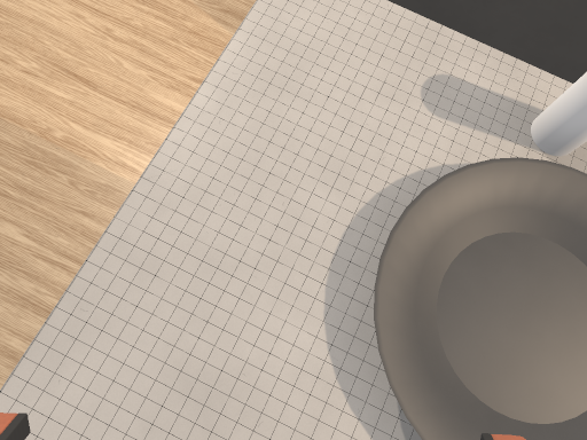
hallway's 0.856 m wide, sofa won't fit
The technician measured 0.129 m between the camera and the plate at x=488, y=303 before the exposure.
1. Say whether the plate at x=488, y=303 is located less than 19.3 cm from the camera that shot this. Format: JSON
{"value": true}
